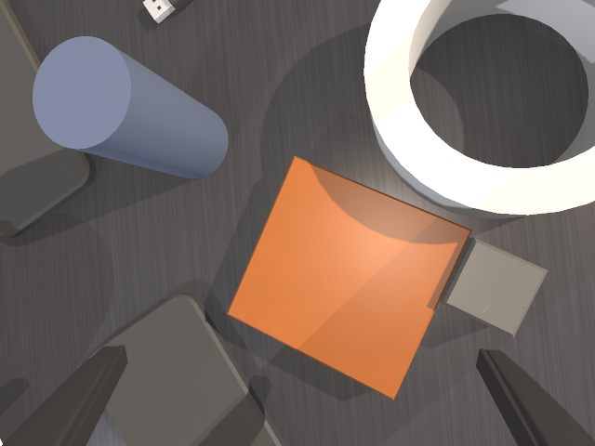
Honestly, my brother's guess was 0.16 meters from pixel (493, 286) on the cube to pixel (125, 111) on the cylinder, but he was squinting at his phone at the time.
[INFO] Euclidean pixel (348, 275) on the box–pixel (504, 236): 0.072 meters
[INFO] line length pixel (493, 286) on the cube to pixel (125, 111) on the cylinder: 0.146 meters
